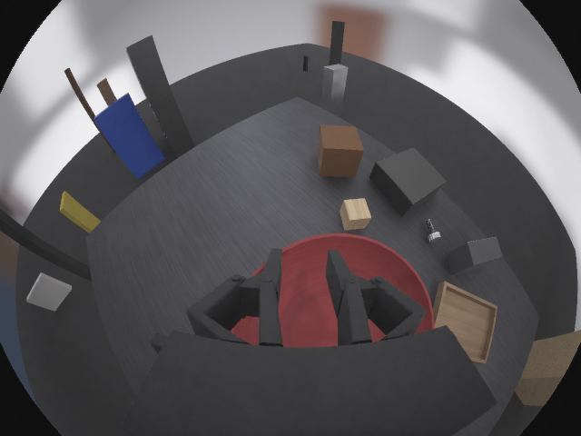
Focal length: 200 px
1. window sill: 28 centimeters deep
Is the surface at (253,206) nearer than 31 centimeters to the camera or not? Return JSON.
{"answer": true}
